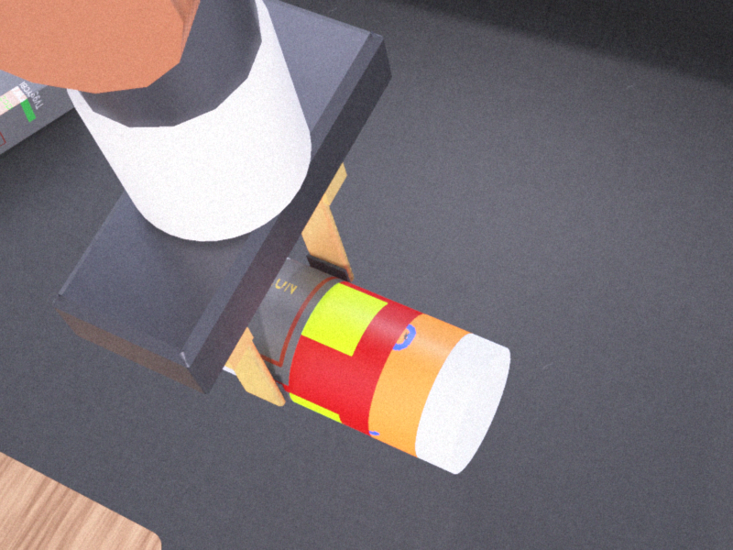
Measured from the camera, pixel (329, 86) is 43.4 cm away.
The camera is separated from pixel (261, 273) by 42.4 cm.
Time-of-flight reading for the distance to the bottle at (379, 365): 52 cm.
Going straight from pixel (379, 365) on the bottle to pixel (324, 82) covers 12.5 cm.
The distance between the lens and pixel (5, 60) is 32.5 cm.
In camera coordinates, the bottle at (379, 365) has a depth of 52 cm.
